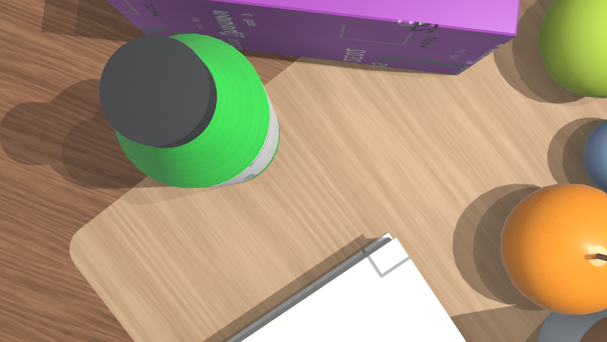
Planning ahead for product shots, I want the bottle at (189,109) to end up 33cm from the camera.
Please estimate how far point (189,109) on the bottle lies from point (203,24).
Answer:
12.6cm
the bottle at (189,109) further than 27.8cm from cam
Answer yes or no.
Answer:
No
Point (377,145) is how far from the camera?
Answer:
32.1cm
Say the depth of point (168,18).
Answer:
27.1cm
